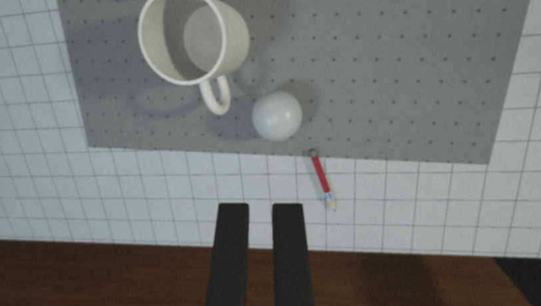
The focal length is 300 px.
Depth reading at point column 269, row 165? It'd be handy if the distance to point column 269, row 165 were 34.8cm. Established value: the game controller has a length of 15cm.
Approximately 37.7cm
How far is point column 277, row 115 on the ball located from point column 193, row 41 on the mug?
Approximately 13.3cm
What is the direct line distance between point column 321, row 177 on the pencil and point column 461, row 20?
Approximately 21.3cm
